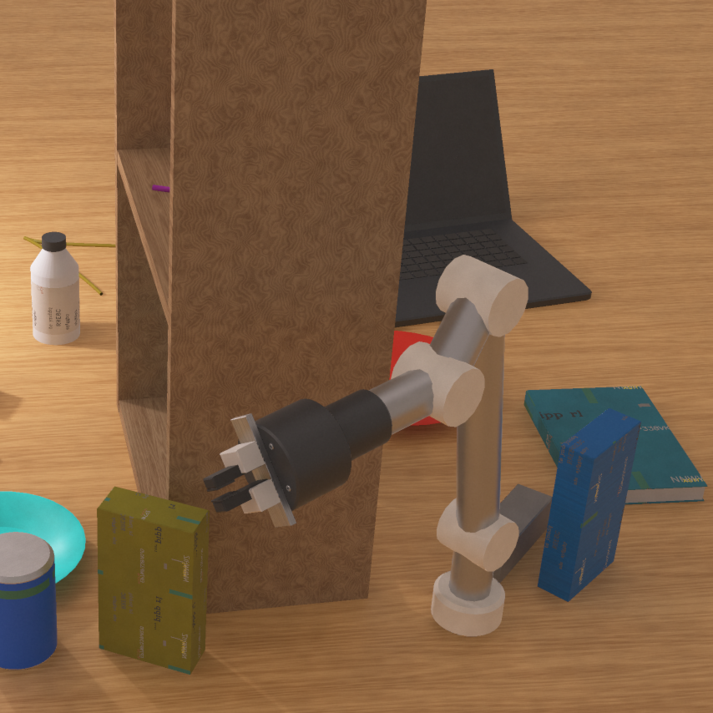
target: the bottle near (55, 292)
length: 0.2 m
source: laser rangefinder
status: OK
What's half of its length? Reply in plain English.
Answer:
That comes to 0.1 m.
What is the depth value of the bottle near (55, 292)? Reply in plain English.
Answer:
The camera is 2.67 m from the bottle near (55, 292).
